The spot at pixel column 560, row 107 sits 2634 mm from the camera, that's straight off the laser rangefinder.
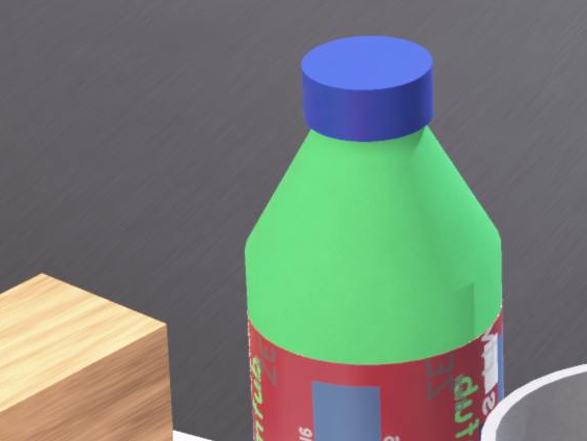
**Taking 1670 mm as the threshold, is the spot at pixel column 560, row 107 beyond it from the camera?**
Yes

